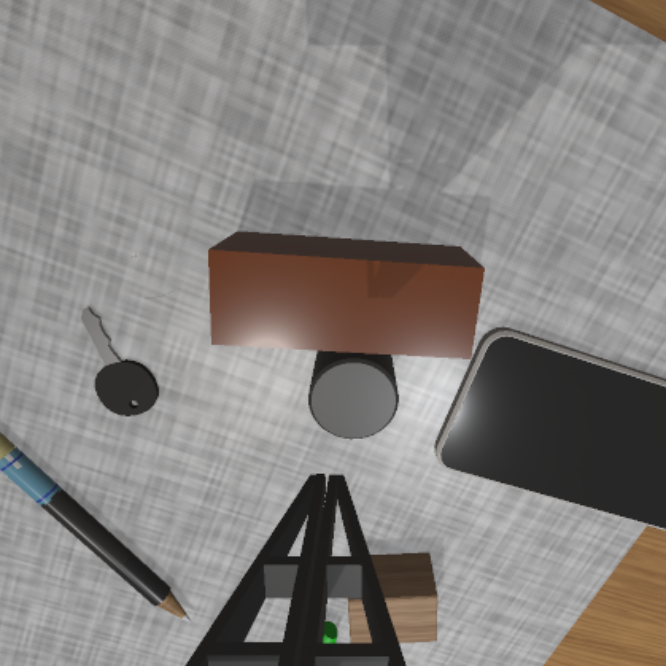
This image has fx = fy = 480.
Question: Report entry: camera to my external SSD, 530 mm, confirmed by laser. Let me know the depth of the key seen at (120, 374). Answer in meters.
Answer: 0.223 metres

